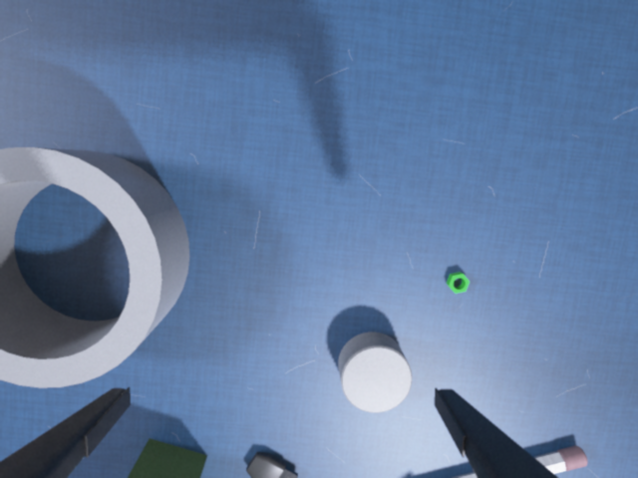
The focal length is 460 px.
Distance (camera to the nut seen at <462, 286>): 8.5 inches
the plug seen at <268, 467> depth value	8.8 inches
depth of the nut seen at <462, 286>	8.5 inches
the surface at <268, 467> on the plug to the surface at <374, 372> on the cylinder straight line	2.9 inches
